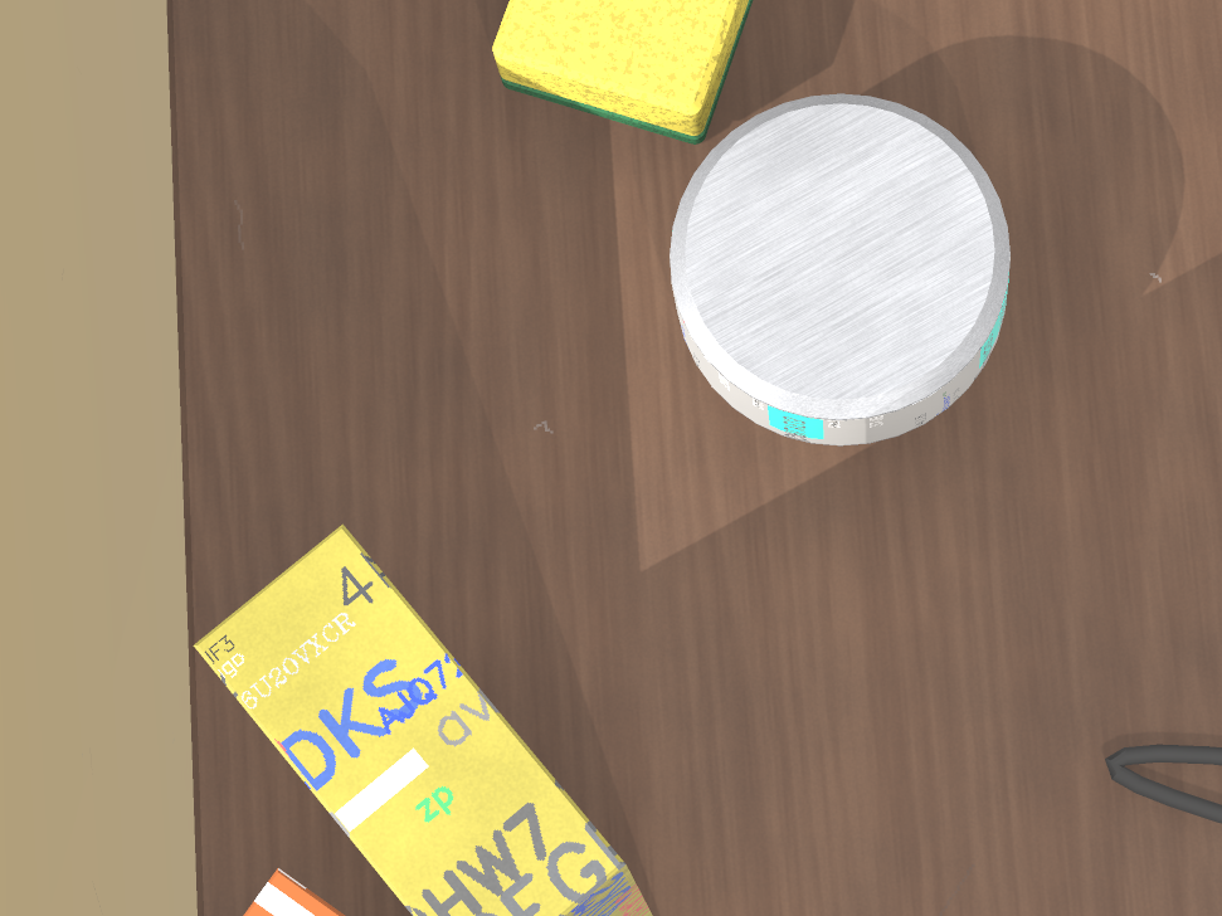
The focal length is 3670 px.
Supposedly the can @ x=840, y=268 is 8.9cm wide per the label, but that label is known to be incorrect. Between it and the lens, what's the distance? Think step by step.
True span ≈ 8.4 cm
Endpoints: (671, 269), (1008, 269)
Apparent span = 1008 - 671 = 337 px
Depth = focal length · true span / apparent span = 3670 · 8.4 / 337 = 91.5 cm
